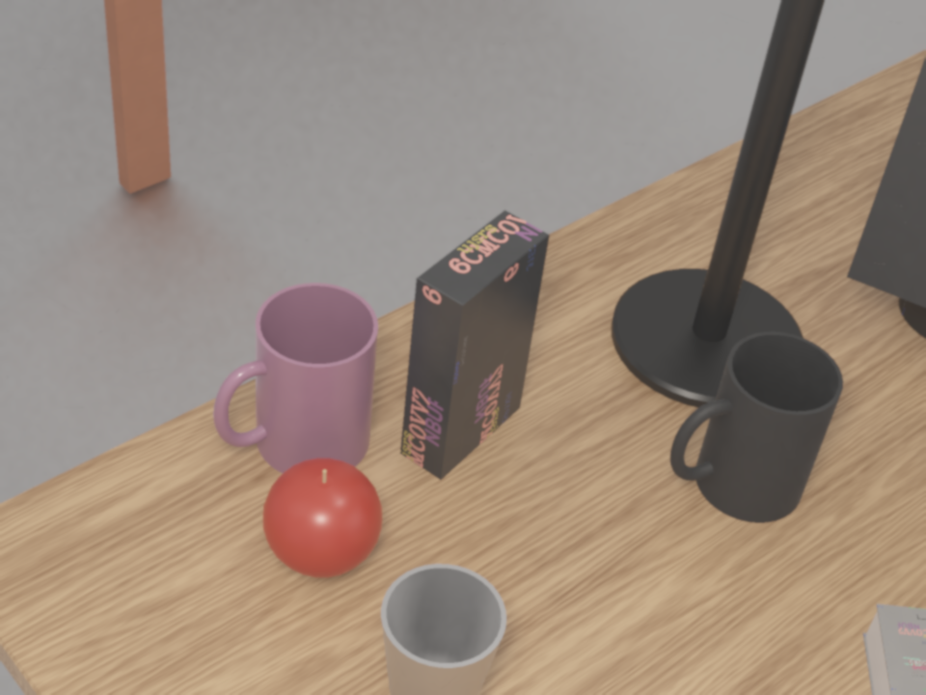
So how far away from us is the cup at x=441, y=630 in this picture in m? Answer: 0.941 metres
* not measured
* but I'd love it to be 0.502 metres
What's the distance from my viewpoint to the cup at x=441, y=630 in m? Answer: 0.941 metres
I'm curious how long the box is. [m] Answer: 0.187 metres
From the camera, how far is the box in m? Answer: 0.997 metres
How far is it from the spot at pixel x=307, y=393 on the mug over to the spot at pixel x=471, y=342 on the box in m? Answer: 0.113 metres
